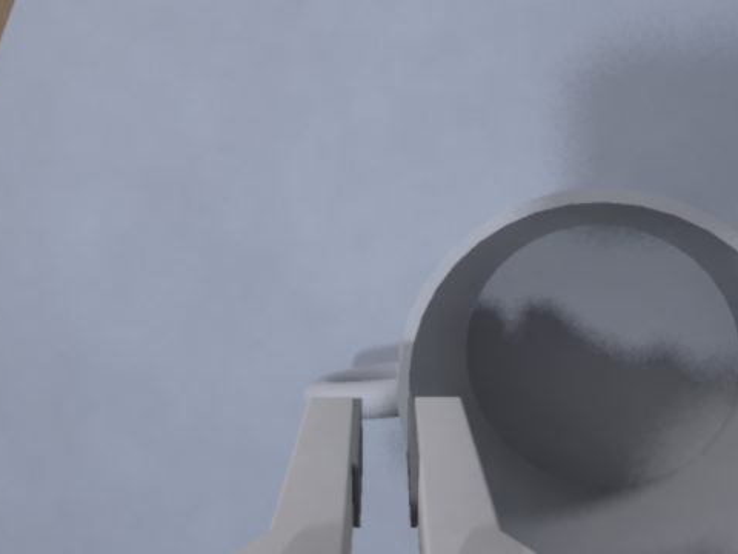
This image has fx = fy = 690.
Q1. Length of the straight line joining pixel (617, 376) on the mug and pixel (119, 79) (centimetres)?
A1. 21.7 centimetres

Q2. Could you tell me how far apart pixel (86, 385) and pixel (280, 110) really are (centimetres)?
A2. 13.7 centimetres

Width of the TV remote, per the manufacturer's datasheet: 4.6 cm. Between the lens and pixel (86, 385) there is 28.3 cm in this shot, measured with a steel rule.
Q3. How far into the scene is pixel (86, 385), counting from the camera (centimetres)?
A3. 28.3 centimetres

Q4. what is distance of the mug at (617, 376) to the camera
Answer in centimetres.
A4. 21.5 centimetres

